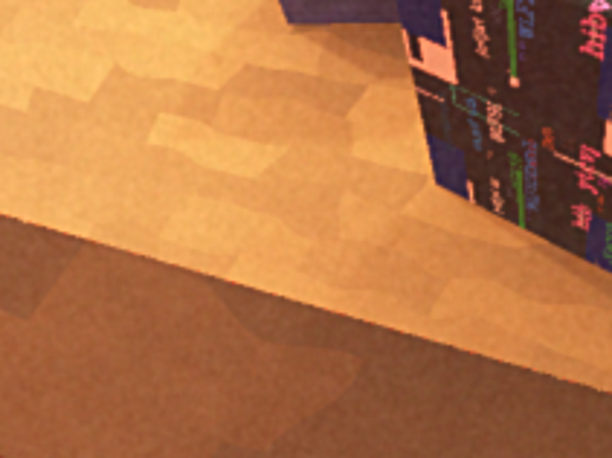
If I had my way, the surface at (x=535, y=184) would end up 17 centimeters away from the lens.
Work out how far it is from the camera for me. 22.8 centimeters
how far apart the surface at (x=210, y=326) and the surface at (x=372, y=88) 10.3 centimeters
